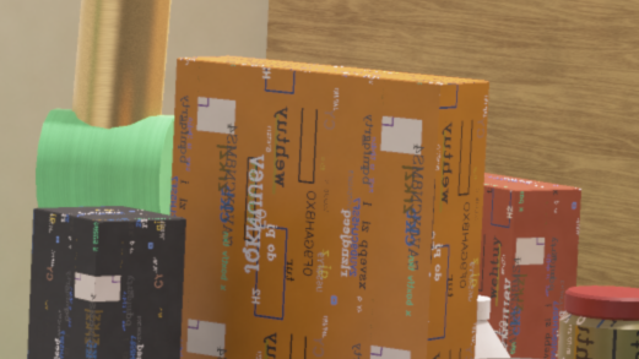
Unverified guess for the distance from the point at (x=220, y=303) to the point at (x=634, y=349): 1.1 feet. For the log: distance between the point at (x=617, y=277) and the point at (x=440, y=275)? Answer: about 11.9 feet
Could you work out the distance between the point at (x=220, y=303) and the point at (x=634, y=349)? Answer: about 0.9 feet
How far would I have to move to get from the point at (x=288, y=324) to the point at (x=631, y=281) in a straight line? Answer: about 11.7 feet
